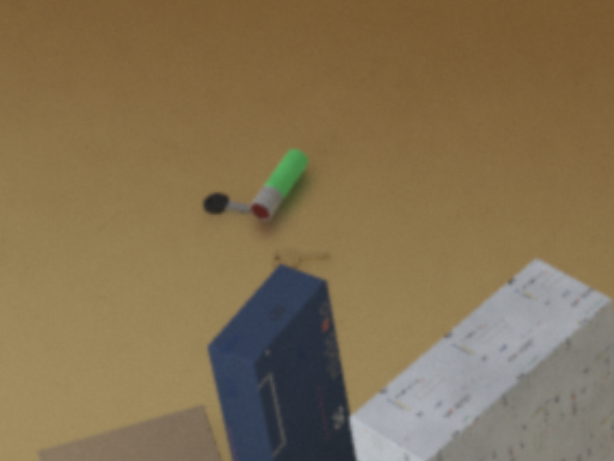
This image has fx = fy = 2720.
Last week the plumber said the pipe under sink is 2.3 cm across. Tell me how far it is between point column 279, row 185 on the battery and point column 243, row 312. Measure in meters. Roughly 0.34 meters in a straight line.
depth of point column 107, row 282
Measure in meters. About 2.06 meters.
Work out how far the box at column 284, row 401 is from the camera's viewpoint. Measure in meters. 1.78 meters from the camera.
